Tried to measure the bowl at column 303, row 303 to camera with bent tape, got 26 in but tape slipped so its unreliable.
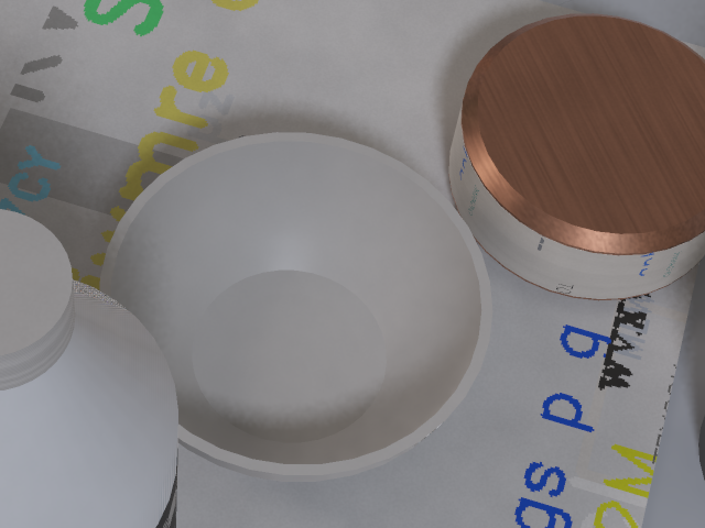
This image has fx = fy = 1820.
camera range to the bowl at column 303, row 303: 21 in
